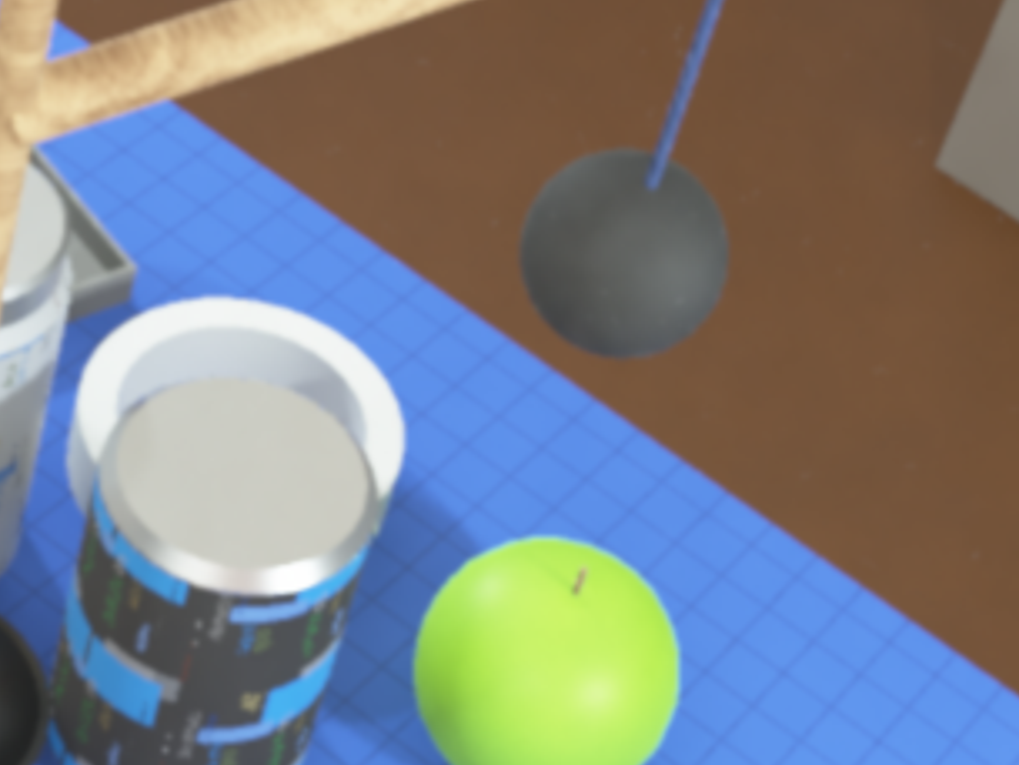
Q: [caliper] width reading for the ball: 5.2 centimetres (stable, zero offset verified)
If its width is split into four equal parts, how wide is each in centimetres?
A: 1.3 cm
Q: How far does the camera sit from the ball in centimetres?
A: 85.8 cm
